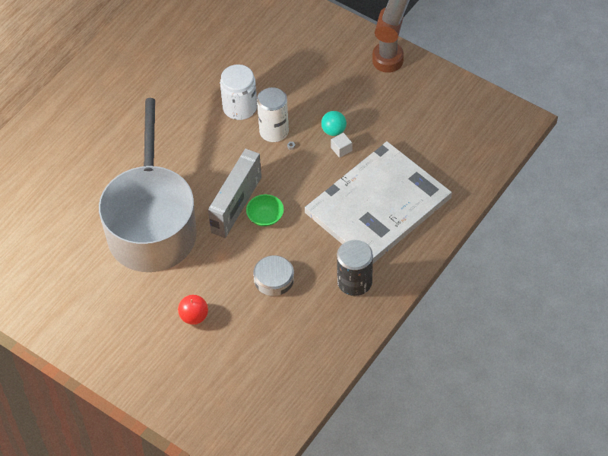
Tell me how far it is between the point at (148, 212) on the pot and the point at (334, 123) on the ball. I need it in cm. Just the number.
46
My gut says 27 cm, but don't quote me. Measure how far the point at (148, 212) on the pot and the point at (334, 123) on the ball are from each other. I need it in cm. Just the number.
46
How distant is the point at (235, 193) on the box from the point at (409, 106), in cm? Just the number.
50
